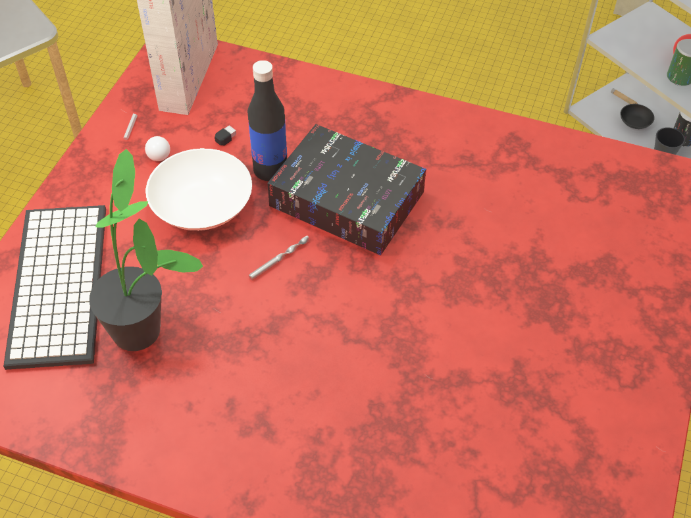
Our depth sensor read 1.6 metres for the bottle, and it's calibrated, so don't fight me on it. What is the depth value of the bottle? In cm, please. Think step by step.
Depth = 160.0 cm (given)
No estimate is needed, so the answer is 160.0 cm.
